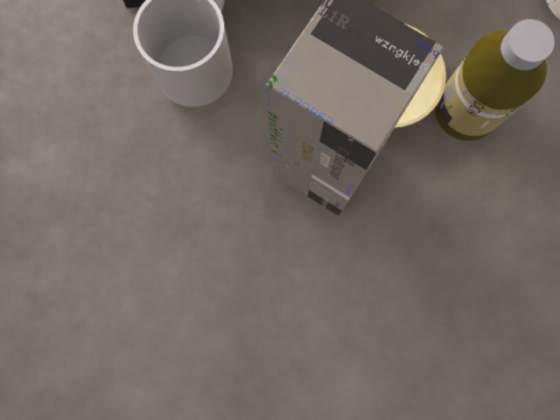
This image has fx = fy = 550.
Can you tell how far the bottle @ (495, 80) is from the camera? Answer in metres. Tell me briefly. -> That's 0.387 metres.
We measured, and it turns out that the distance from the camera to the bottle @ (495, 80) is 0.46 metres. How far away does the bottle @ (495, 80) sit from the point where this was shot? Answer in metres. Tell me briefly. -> That's given as 0.46 metres.
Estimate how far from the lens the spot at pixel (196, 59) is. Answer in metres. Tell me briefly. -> Depth: 0.59 metres.
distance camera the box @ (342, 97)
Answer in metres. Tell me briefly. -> The depth is 0.338 metres.
